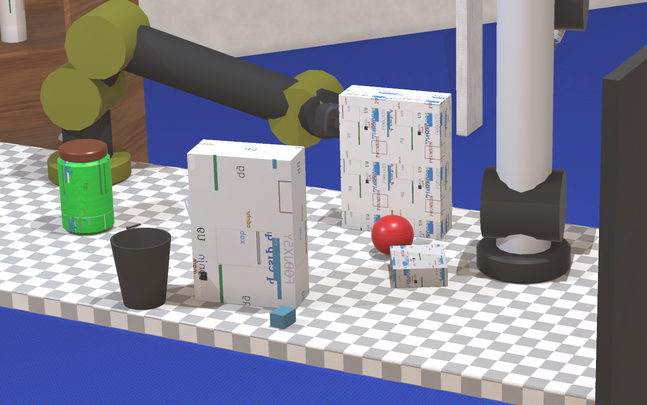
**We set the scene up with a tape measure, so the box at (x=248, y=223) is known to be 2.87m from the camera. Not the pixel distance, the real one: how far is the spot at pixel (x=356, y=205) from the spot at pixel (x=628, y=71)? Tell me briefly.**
Straight line: 0.84m.

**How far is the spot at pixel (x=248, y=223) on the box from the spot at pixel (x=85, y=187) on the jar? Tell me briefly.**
0.43m

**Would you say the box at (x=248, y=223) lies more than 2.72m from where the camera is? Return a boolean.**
True

